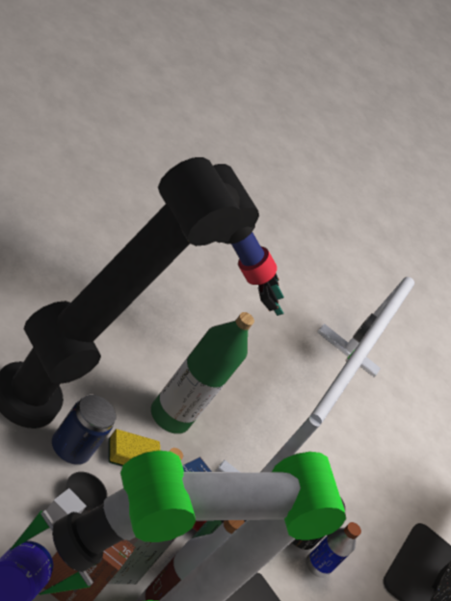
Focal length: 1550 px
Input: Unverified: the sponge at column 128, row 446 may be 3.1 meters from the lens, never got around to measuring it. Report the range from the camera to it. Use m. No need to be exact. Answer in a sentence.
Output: The sponge at column 128, row 446 is at a depth of 2.9 meters.
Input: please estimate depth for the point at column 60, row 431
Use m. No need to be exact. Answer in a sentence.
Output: The point at column 60, row 431 sits 2.8 meters from the camera.
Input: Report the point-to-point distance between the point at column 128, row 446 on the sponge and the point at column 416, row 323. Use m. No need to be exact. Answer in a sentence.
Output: A straight line from the point at column 128, row 446 on the sponge to the point at column 416, row 323 would be 1 meter long.
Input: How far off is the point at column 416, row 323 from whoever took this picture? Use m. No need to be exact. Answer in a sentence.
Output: Measured from the camera, the point at column 416, row 323 is 3.6 meters away.
